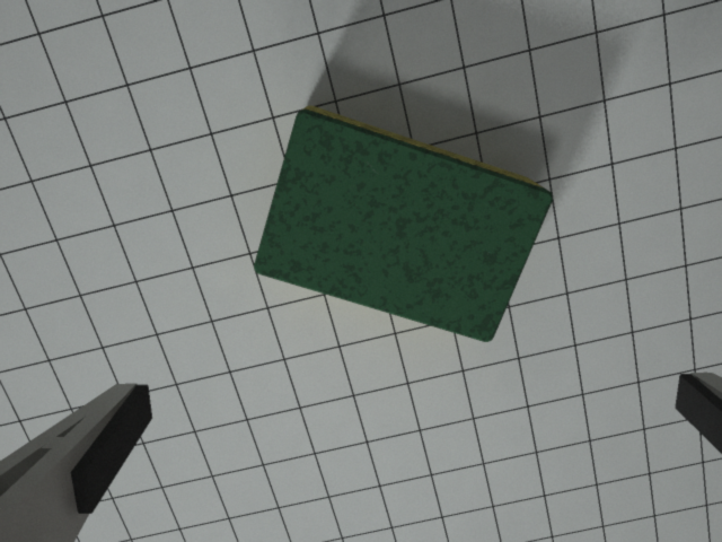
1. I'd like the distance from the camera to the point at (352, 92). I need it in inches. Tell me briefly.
Somewhere near 8.5 in.
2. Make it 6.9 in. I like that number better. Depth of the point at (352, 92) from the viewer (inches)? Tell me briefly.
Looks like 8.5 in.
